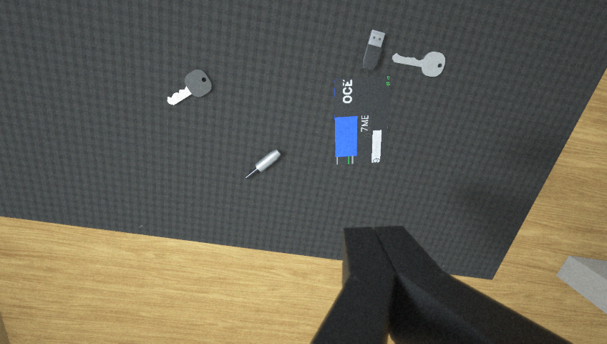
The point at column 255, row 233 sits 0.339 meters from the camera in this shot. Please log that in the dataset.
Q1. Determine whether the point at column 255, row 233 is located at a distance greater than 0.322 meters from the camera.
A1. Yes.

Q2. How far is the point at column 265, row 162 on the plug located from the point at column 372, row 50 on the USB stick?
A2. 0.164 meters.

